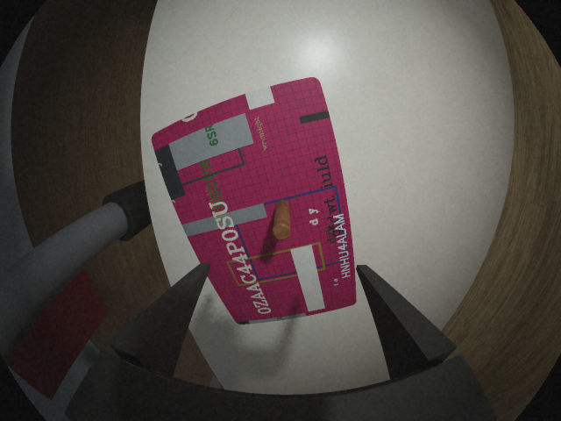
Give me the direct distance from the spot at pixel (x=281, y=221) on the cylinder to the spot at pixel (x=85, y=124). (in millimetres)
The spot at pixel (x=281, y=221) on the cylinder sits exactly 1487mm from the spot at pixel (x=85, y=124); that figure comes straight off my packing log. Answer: 1487mm
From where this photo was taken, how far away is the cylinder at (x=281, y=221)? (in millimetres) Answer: 168mm
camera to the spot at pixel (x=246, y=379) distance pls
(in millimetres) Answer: 418mm
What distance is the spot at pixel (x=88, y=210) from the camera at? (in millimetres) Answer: 929mm
